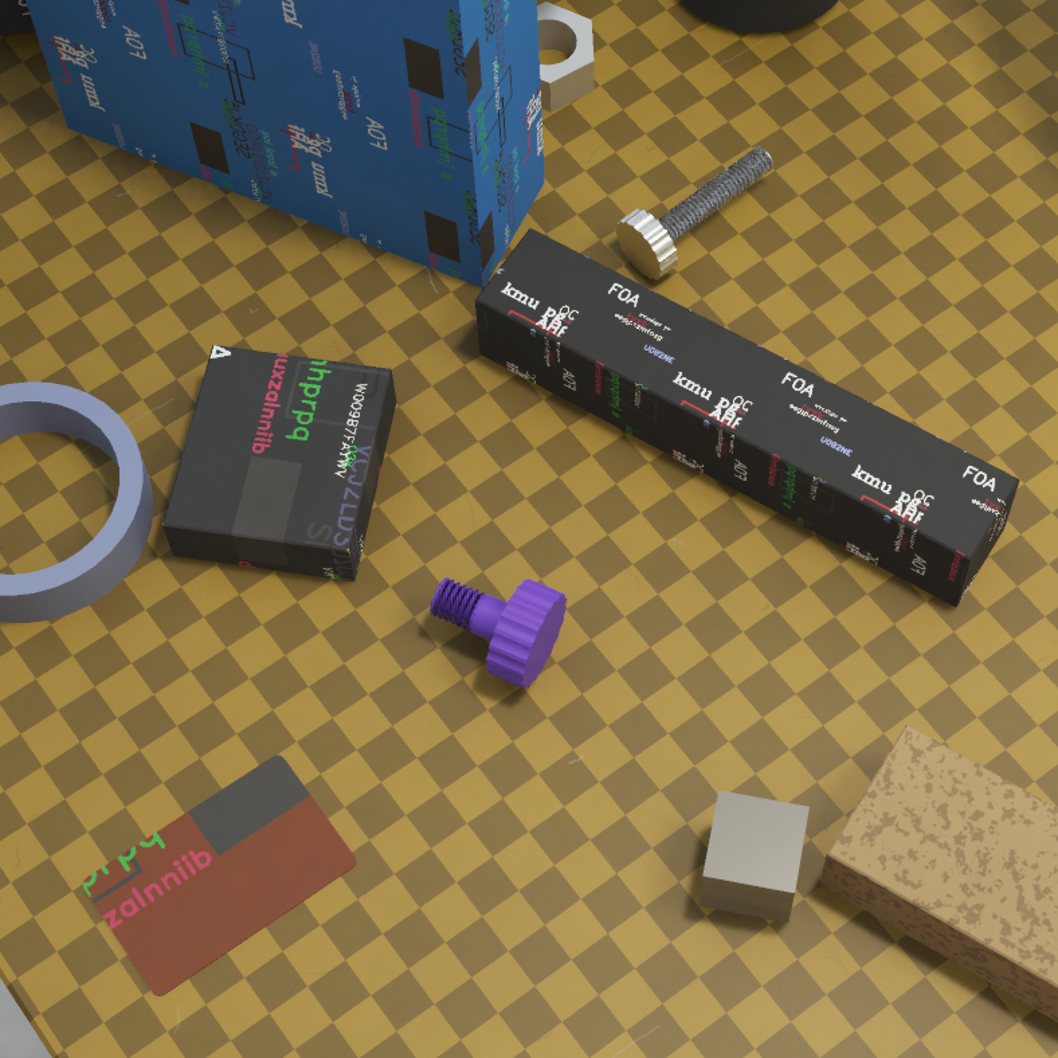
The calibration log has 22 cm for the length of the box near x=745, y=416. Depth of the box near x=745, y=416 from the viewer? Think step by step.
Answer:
Physical size ≈ 22.0 cm (from the question)
Opposite edges: (490, 279), (993, 546)
Size in the image = √((993 − 490)² + (546 − 279)²) = 569 px
Focal length ≈ 2370 px
Distance = focal length × physical size ÷ size in the image = 2370 × 22.0 ÷ 569 = 91.6 cm
